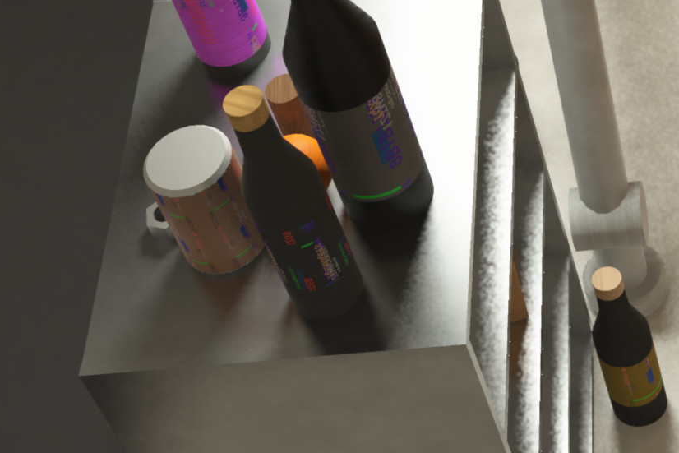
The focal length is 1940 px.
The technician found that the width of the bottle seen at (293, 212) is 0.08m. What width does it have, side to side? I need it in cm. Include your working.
Real span ≈ 8.0 cm, as given
There's nothing to calculate: the width is 8.0 cm.
